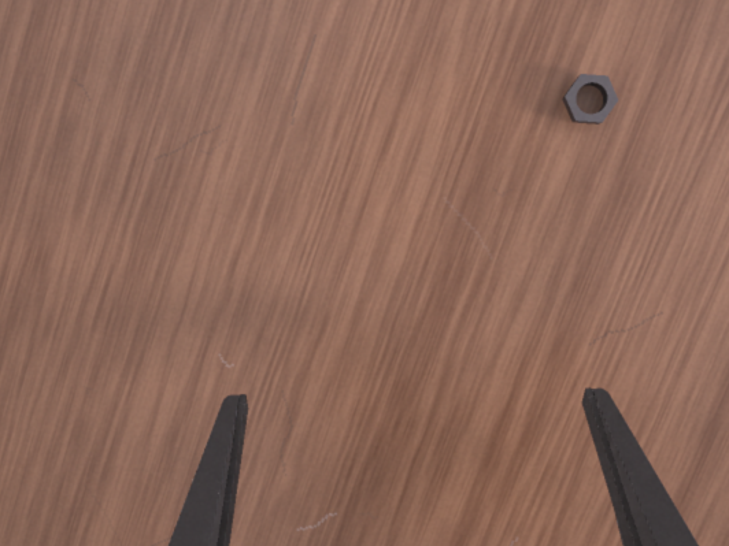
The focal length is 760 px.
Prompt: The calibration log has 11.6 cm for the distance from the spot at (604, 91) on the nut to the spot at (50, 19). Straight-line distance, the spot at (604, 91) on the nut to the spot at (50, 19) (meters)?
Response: Taking depth into account, the spot at (604, 91) on the nut and the spot at (50, 19) are 0.116 m apart.

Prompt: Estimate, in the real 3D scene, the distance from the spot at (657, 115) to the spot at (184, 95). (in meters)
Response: Going straight from the spot at (657, 115) to the spot at (184, 95) covers 0.097 m.

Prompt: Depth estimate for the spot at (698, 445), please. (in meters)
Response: The depth at the spot at (698, 445) is 0.159 m.

